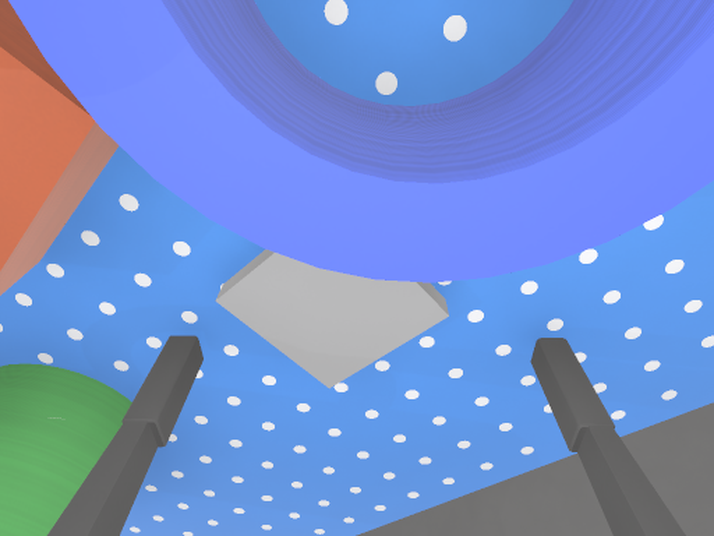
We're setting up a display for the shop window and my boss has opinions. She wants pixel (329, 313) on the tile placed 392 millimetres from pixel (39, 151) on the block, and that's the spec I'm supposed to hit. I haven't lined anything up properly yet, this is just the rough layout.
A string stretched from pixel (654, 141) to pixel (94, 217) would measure 133 millimetres.
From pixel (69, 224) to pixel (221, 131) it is 90 millimetres.
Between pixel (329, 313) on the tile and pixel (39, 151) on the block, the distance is 80 millimetres.
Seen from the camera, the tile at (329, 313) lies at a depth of 132 millimetres.
